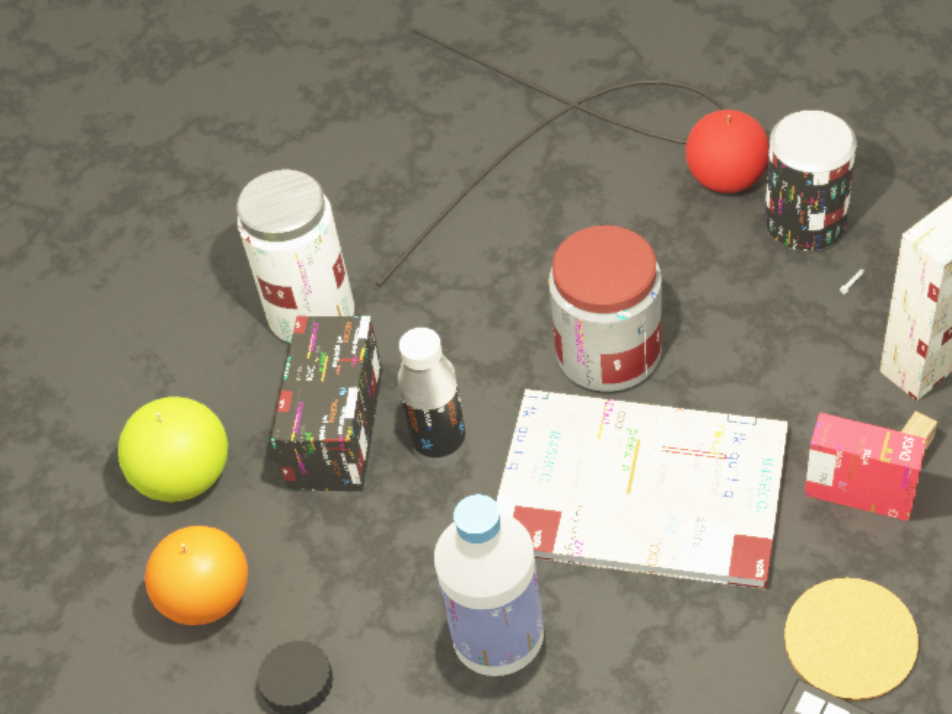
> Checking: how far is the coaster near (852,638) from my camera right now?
Approximately 119 centimeters.
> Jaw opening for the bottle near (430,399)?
The bottle near (430,399): about 4.2 centimeters.
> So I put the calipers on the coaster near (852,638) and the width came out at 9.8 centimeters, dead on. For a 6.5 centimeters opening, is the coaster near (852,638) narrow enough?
No
